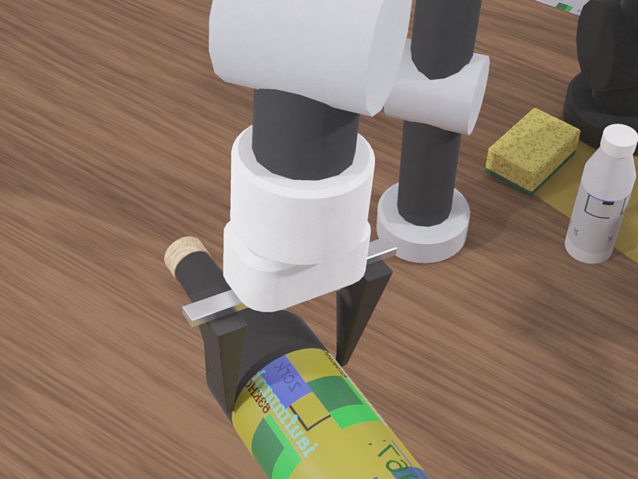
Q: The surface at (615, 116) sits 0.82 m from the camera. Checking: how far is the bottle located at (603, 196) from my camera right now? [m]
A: about 0.696 m
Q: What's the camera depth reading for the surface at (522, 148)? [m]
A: about 0.794 m
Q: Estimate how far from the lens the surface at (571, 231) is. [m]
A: about 0.74 m
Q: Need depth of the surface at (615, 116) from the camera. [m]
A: 0.82 m
